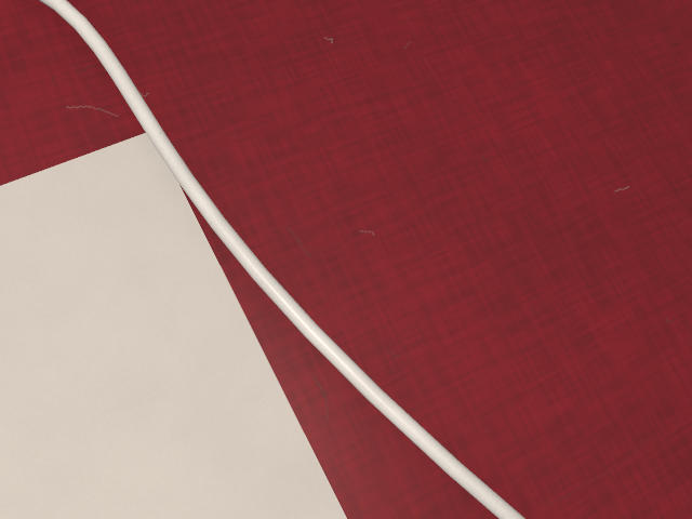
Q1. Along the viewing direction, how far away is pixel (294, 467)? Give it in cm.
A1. 18.5 cm.

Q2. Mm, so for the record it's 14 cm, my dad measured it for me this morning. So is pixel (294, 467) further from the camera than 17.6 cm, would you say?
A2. Nope.

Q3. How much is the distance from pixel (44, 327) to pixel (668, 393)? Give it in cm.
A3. 15.3 cm.

